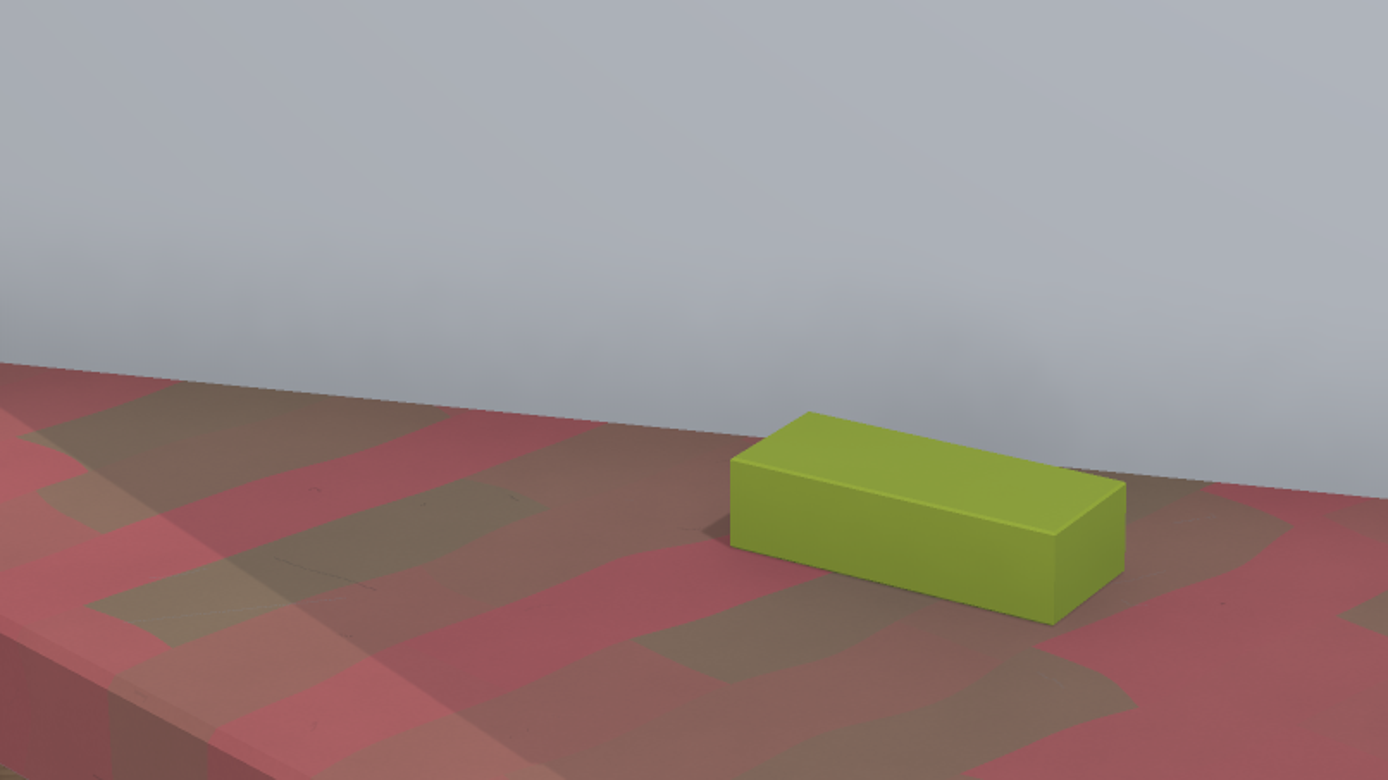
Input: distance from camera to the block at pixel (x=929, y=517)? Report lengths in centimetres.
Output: That's 72.4 centimeters.
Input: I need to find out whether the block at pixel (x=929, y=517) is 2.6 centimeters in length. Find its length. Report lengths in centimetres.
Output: Looks like 7.3 centimeters.
